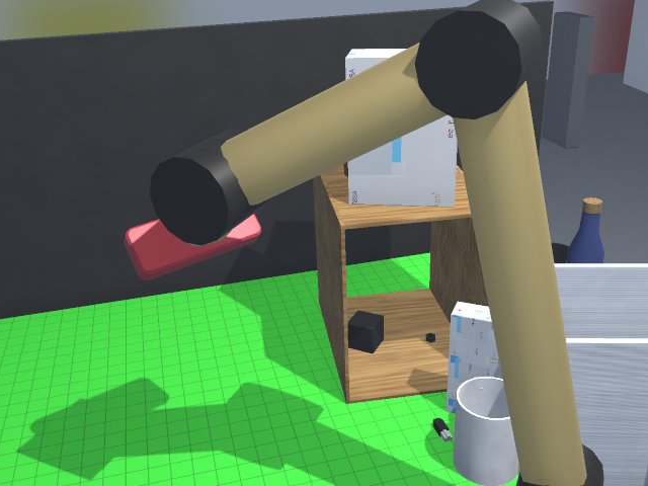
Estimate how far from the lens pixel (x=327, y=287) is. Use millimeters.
The depth is 1162 mm.
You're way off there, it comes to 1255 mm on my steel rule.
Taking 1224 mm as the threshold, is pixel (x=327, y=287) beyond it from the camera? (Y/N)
Y
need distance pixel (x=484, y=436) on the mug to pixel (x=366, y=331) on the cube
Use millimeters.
I get 358 mm.
